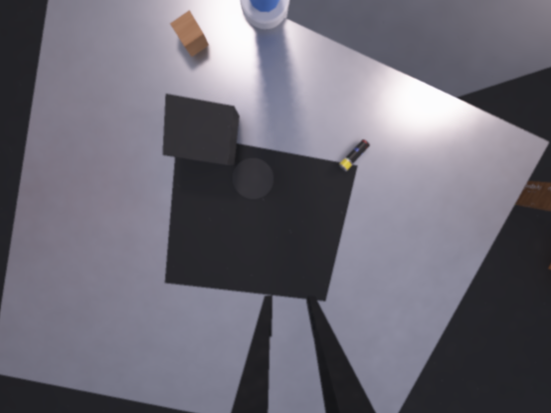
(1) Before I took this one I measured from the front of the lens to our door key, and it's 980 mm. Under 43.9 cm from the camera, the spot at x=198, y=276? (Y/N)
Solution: N
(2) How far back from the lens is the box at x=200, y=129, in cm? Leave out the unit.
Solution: 38
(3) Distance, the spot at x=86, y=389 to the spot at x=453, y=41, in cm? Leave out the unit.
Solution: 129.5
